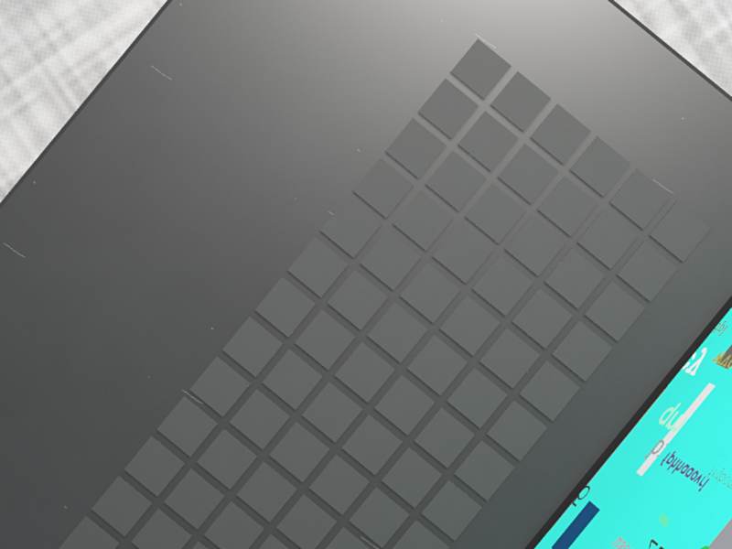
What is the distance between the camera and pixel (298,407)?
In camera coordinates, pixel (298,407) has a depth of 24 in.
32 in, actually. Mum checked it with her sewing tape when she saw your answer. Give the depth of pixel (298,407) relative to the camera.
The z-distance from the camera to pixel (298,407) is 32 in.
